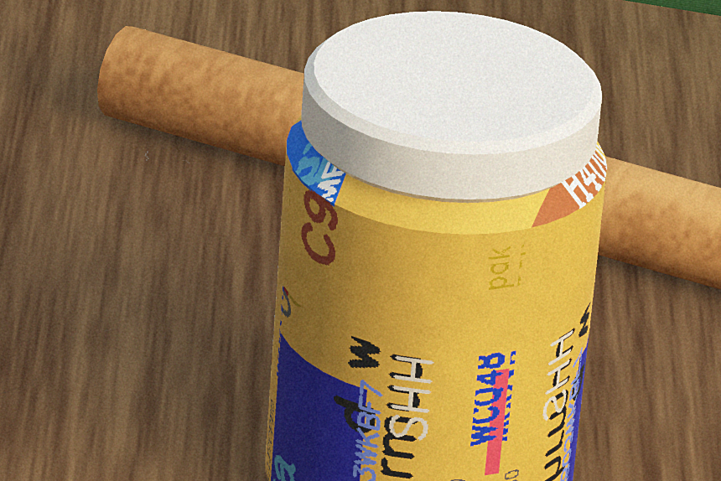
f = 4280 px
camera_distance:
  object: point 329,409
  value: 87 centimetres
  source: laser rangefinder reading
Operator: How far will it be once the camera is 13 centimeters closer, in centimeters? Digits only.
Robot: 74
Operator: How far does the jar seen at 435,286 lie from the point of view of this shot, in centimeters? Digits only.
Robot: 84.7
